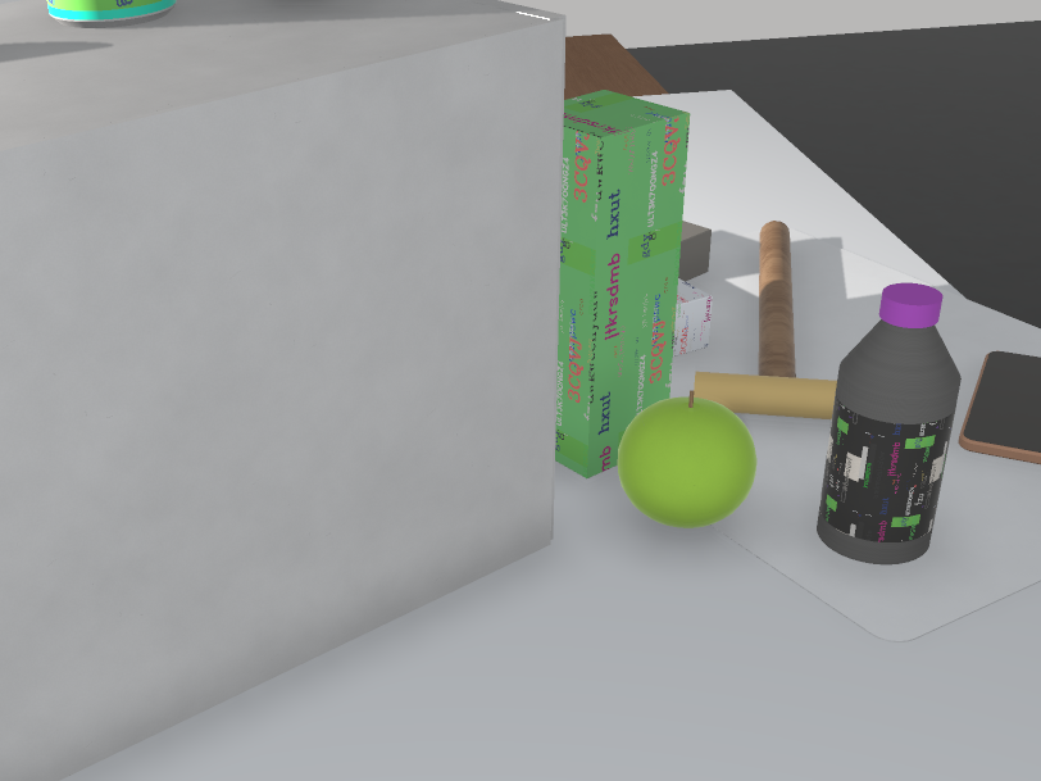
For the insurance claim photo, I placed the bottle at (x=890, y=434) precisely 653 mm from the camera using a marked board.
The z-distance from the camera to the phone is 803 mm.
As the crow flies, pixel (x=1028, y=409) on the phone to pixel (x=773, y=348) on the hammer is 149 mm.
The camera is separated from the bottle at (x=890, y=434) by 653 mm.
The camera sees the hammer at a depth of 855 mm.
